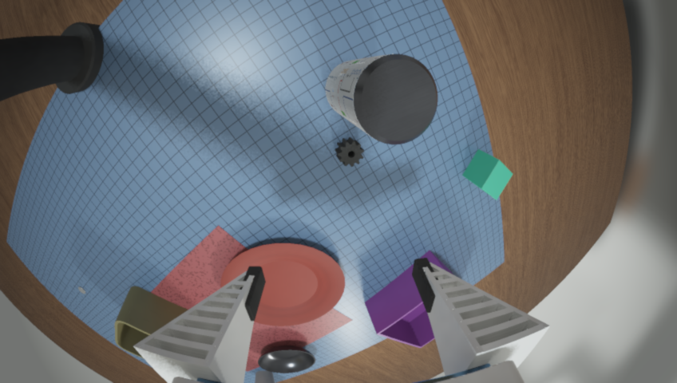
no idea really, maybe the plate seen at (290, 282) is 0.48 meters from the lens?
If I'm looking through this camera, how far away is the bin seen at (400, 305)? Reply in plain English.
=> The bin seen at (400, 305) has a depth from the camera of 0.381 meters.
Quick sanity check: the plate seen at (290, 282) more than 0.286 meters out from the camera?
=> yep
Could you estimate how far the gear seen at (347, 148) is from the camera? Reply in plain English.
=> The camera depth at the gear seen at (347, 148) is 0.277 meters.
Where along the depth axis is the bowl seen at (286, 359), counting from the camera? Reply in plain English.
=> The camera depth at the bowl seen at (286, 359) is 0.482 meters.
